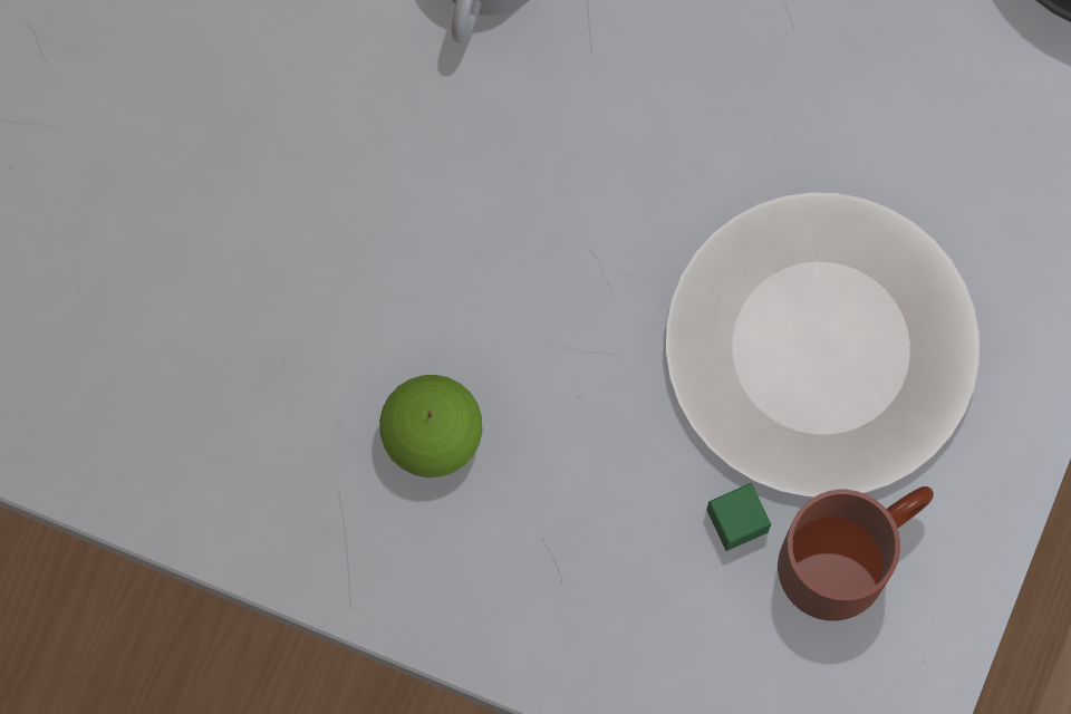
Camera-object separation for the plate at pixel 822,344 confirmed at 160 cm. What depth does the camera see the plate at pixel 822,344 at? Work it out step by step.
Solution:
Distance from the camera = 160.0 cm (from the question)
There's nothing to calculate: the depth is 160.0 cm.
